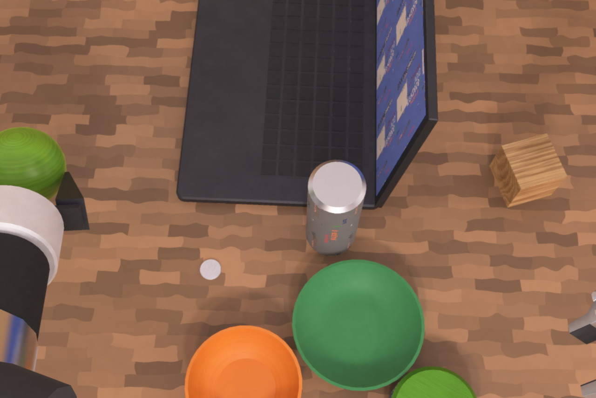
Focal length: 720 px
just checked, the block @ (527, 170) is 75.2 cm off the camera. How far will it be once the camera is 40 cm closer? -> 35.2 cm.
